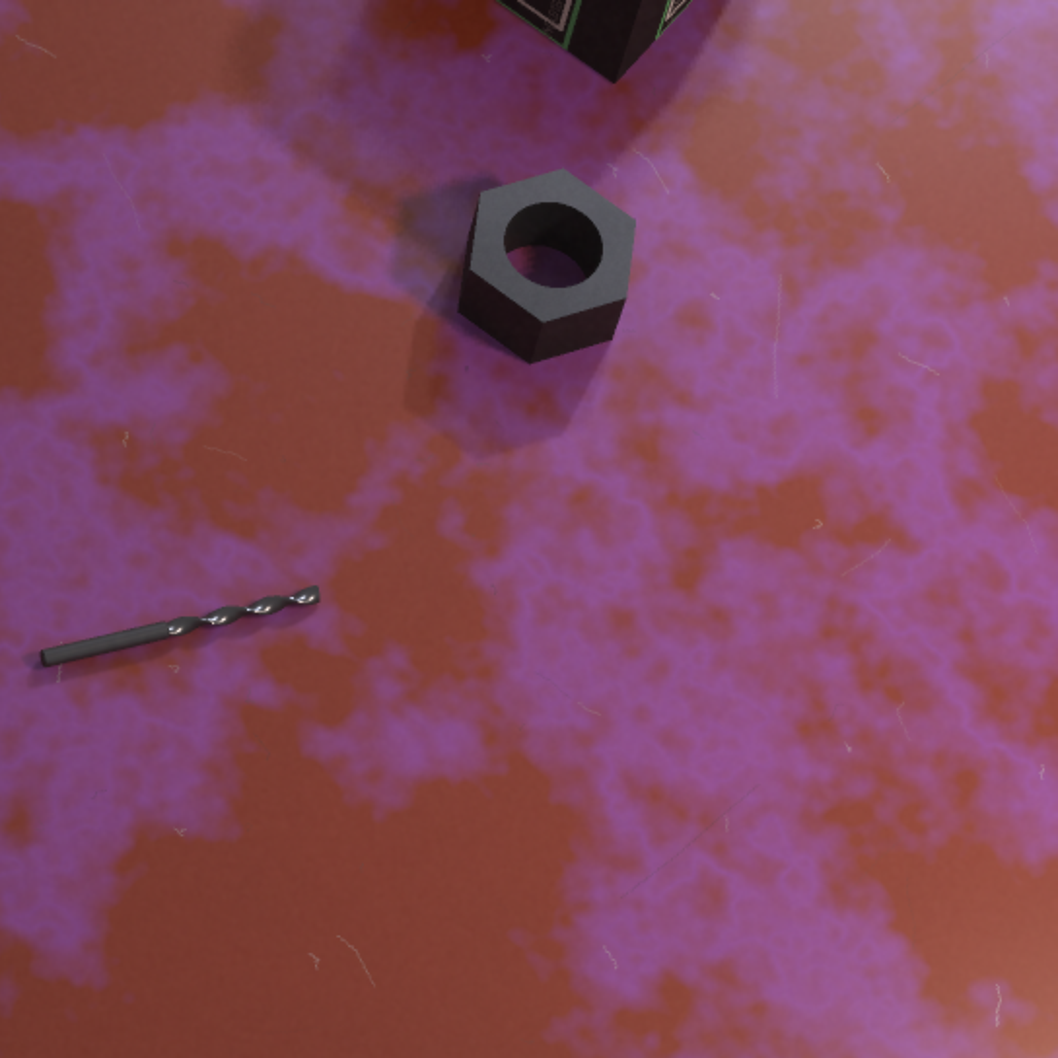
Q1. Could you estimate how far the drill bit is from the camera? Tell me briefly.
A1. 1.32m from the camera.

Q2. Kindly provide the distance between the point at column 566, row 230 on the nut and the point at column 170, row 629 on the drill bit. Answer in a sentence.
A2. I'd say 0.15m.

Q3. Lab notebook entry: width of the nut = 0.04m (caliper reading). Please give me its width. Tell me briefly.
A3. 0.04m

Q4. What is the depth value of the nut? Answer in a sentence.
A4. It's 1.37m away.

